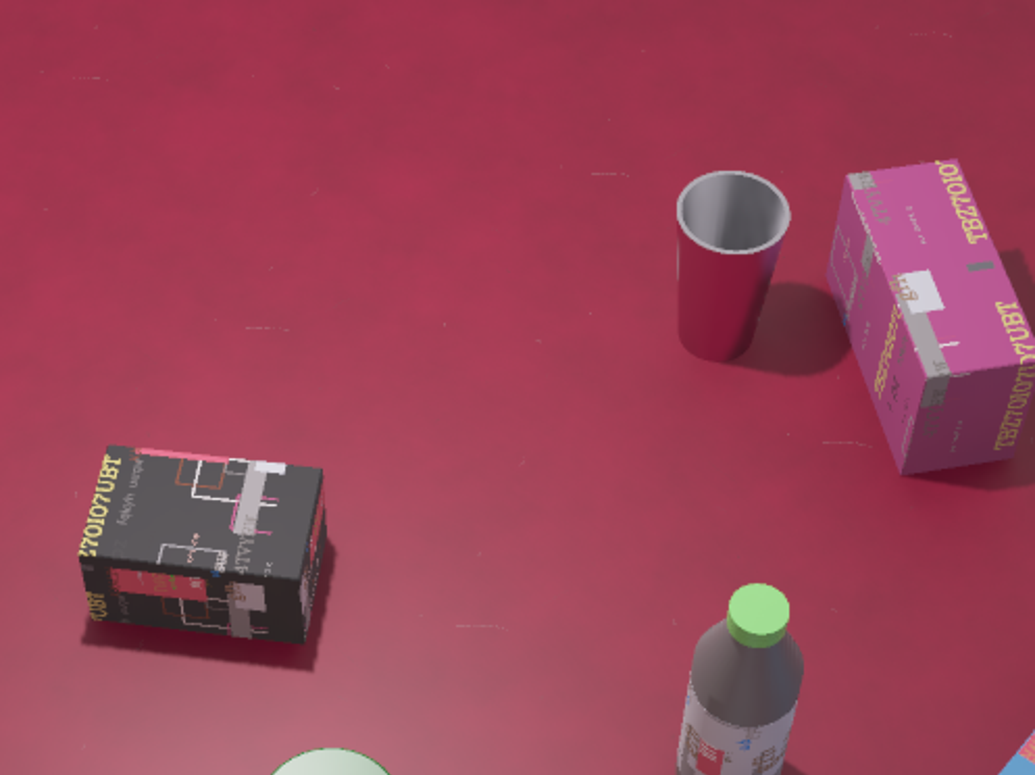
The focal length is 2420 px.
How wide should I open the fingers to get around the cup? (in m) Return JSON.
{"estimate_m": 0.06}

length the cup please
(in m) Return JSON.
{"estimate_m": 0.12}

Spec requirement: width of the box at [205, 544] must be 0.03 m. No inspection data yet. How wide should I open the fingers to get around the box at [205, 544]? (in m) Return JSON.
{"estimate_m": 0.14}

